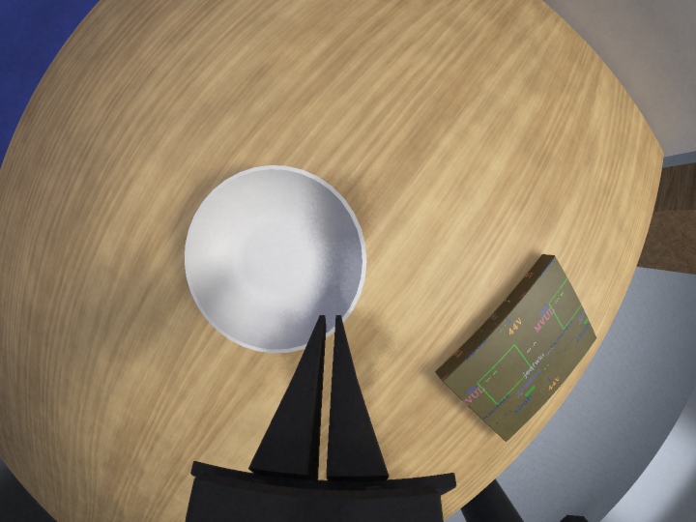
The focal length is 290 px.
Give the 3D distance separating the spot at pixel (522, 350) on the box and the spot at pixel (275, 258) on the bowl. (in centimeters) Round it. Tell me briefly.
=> About 24 cm apart.
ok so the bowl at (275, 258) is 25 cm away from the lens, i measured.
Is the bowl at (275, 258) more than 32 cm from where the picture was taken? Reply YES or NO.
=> NO
